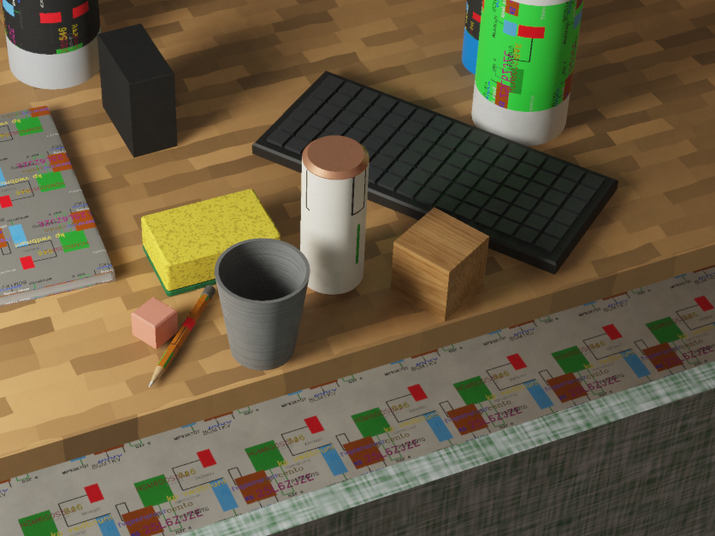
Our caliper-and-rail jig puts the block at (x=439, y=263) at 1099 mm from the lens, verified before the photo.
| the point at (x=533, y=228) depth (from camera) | 1171 mm |
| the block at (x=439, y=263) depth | 1099 mm |
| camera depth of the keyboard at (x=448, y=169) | 1210 mm |
